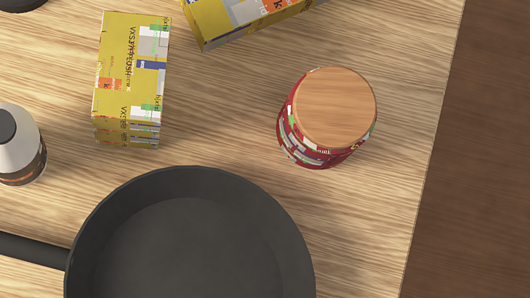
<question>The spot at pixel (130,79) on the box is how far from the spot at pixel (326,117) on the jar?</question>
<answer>18.2cm</answer>
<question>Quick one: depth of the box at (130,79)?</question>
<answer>121.3cm</answer>
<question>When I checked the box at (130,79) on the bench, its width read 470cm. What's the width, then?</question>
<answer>That 470cm doesn't fit this picture. I'd estimate 6.1cm.</answer>
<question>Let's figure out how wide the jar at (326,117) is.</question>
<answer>8cm</answer>
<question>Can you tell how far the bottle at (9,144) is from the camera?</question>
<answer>119.6cm</answer>
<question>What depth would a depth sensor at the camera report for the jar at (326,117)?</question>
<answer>123.6cm</answer>
